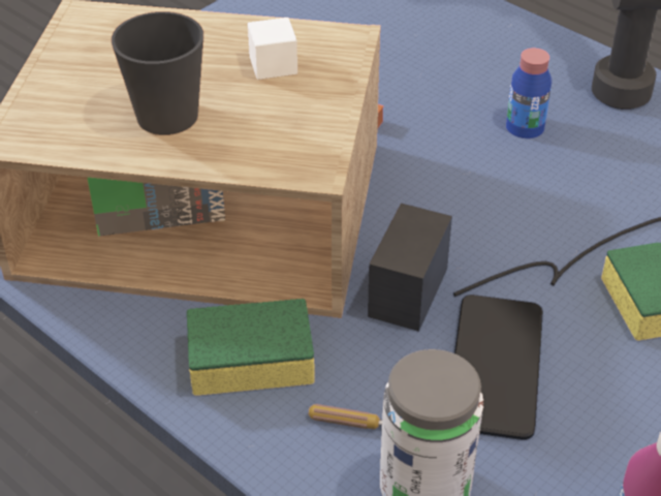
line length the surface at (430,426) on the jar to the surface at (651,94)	64.1 cm.
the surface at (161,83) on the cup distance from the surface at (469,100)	46.1 cm.
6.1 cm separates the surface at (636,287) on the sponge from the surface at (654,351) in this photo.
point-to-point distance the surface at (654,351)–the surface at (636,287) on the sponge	6.1 cm.
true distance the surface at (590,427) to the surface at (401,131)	43.9 cm.
